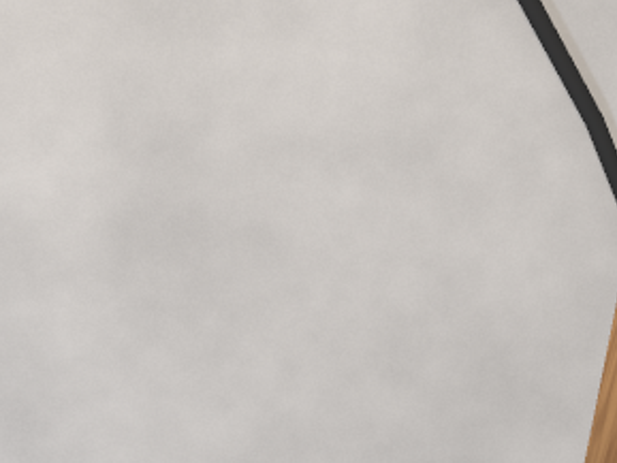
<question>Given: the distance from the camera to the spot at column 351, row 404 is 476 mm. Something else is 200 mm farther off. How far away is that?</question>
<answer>That comes to 676 mm.</answer>
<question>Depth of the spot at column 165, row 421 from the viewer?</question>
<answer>469 mm from the camera.</answer>
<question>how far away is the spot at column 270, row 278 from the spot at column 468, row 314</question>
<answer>I get 85 mm.</answer>
